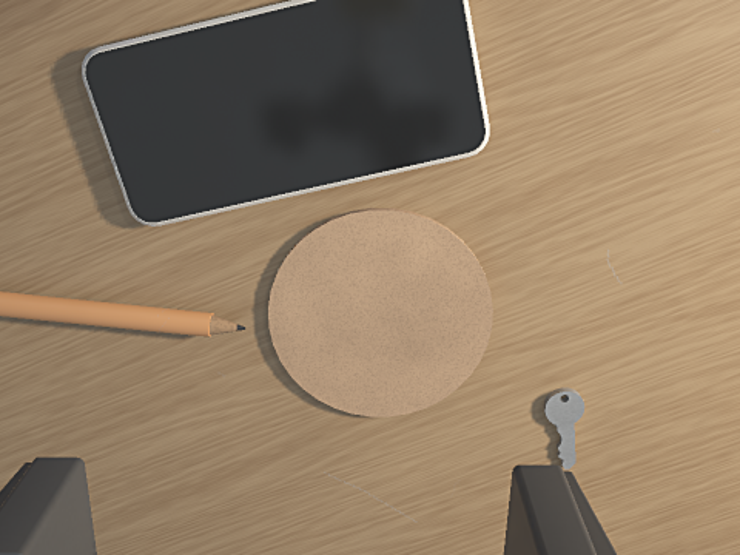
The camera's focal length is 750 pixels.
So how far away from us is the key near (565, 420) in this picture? 34.8 cm or so.
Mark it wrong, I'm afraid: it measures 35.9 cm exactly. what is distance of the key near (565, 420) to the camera The depth is 35.9 cm.
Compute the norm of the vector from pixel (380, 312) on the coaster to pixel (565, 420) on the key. 10.5 cm
